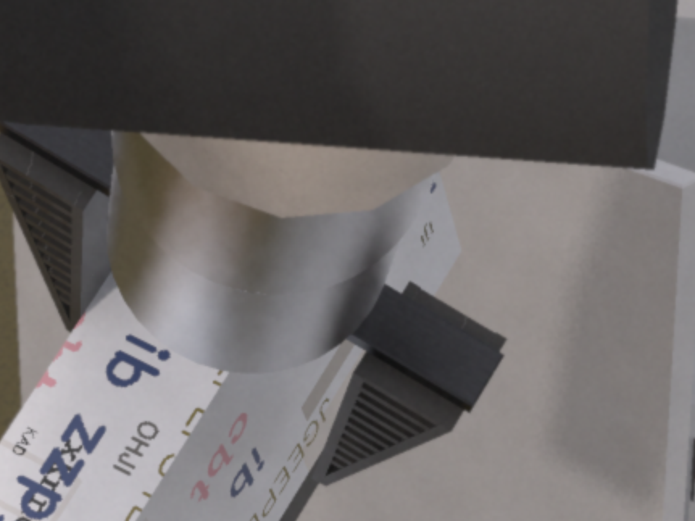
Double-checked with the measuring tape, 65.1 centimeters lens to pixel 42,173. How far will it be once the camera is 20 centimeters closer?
45.1 centimeters.
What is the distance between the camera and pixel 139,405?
Approximately 72.3 centimeters.
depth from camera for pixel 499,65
Approximately 43.5 centimeters.
